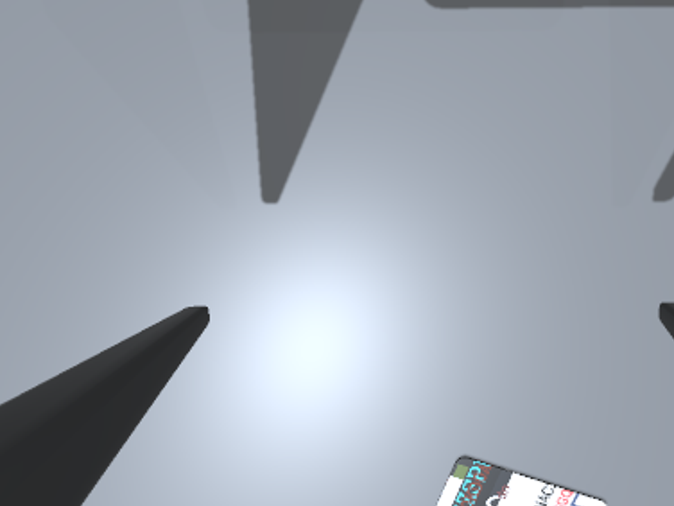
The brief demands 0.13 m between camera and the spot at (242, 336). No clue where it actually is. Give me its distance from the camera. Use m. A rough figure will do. 0.18
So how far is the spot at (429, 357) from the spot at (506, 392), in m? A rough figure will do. 0.03
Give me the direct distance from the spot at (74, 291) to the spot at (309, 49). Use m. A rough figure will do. 0.1
